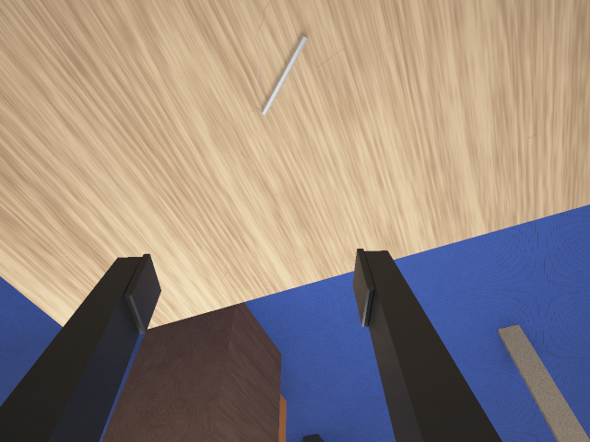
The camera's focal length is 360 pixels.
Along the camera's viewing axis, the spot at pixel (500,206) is 14 inches out.
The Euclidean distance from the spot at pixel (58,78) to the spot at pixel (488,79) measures 13.3 inches.
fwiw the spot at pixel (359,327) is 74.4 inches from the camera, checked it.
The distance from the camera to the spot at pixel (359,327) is 74.4 inches.
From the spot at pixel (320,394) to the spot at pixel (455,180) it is 89 inches.
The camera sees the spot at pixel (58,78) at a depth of 11.1 inches.
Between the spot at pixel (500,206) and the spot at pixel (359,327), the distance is 64.8 inches.
